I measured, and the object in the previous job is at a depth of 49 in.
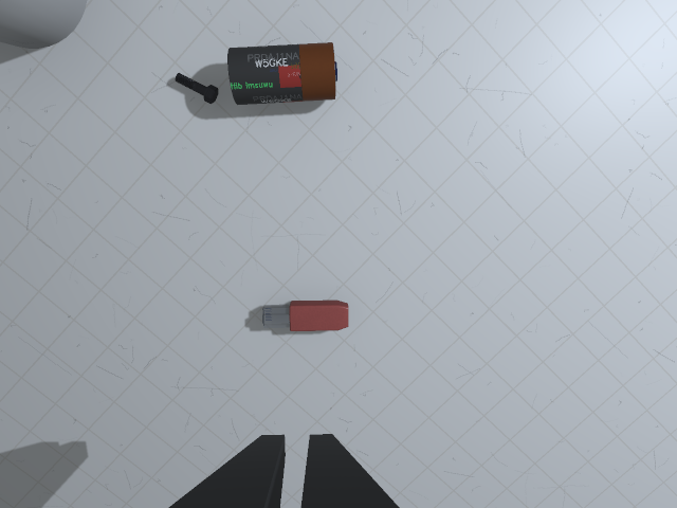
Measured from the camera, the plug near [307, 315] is 9 in away.
